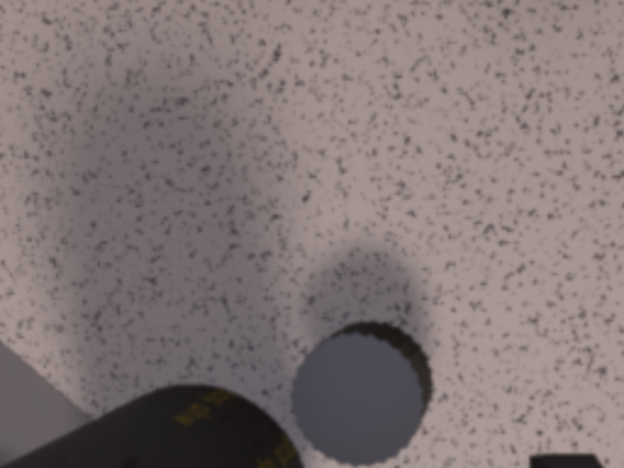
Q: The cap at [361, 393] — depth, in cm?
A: 20.8 centimetres.
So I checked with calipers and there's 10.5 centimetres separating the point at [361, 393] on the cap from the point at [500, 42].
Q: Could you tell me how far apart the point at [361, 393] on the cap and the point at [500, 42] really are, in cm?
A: 10.5 centimetres.
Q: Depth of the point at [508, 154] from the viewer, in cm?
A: 21.8 centimetres.
